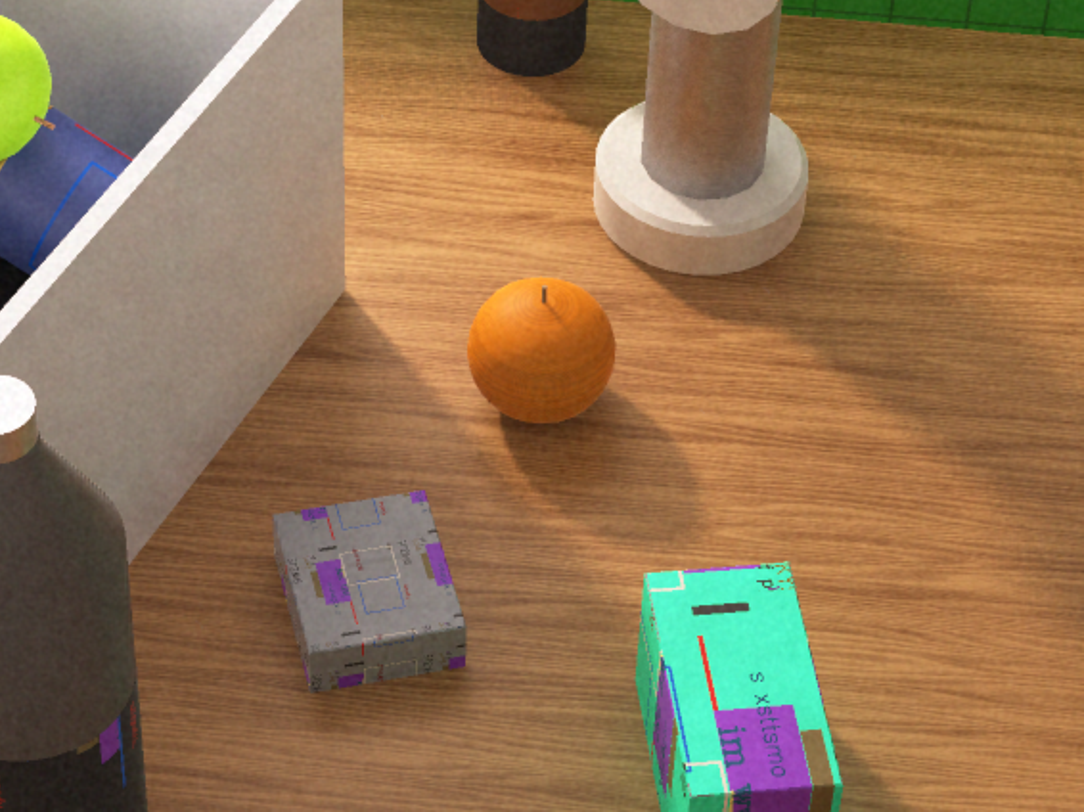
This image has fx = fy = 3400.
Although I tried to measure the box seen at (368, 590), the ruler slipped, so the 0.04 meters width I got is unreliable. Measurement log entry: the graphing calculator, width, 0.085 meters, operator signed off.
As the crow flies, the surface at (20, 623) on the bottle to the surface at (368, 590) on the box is 0.31 meters.
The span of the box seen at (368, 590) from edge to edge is 0.08 meters.
